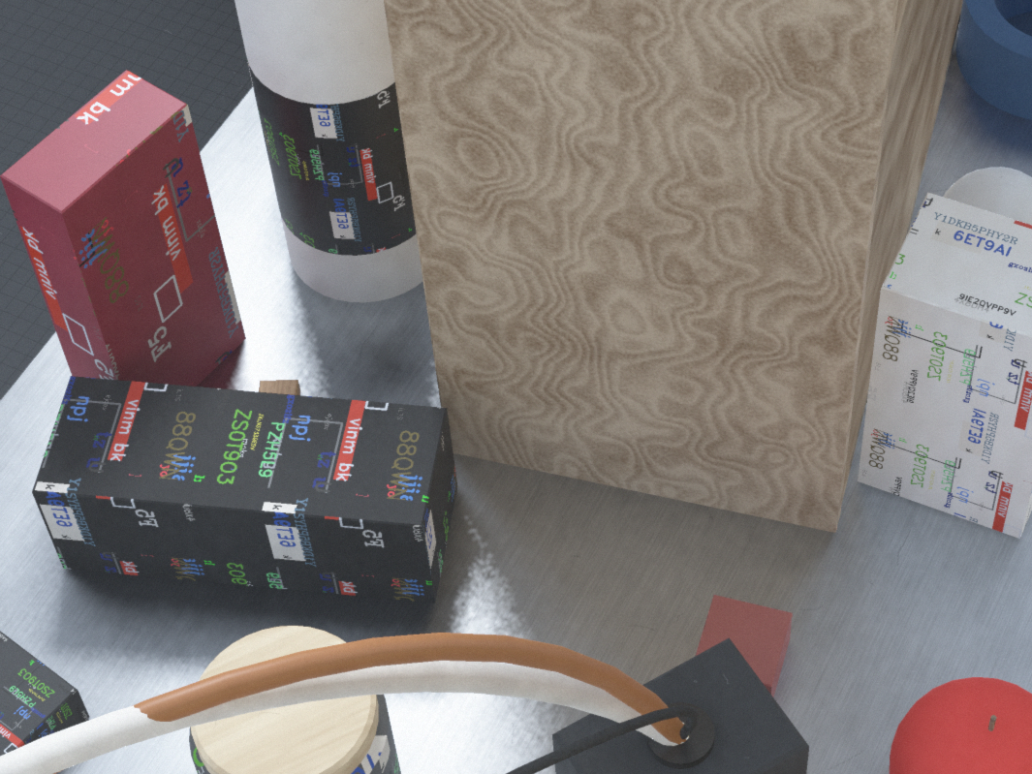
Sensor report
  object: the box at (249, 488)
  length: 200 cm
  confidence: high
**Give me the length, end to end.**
It looks closer to 200 mm, so I'd double-check that 200 cm.

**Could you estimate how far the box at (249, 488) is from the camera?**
Around 1052 mm.

